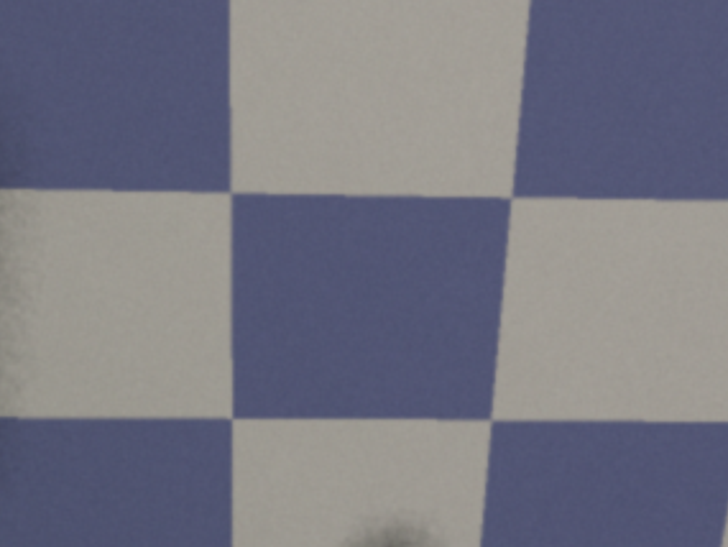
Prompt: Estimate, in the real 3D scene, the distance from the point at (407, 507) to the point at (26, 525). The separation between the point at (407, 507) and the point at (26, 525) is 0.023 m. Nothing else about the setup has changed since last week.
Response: 0.023 m

